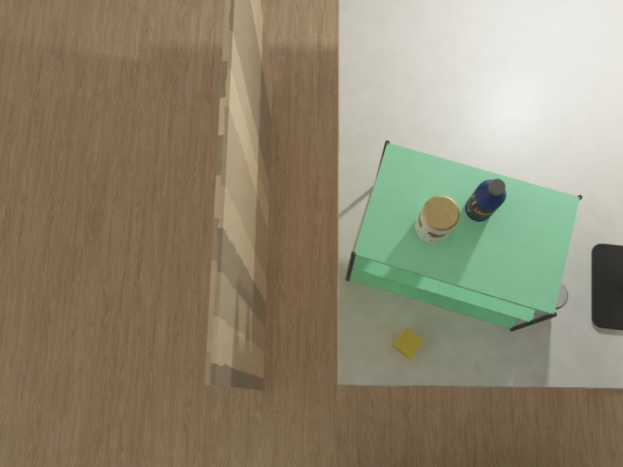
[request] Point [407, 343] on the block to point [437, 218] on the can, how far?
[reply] 0.42 m
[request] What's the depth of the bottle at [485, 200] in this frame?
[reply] 1.25 m
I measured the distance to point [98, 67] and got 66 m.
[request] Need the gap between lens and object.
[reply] 66 m can't be right. It looks like about 2.51 m.
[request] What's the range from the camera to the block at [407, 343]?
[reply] 1.54 m
